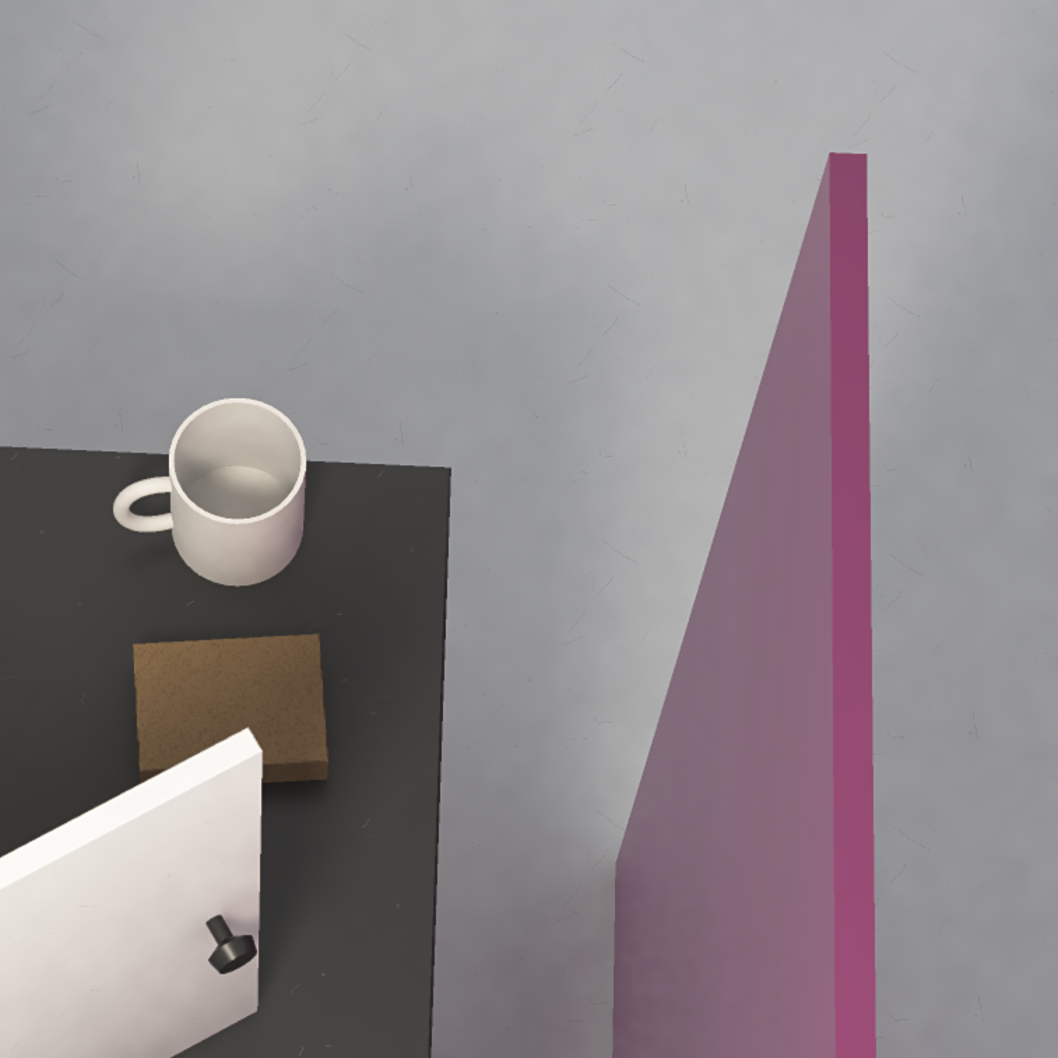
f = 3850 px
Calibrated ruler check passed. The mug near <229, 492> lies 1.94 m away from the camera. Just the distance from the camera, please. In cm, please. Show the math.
Depth = 194.0 cm, as given
No estimate is needed, so the answer is 194.0 cm.
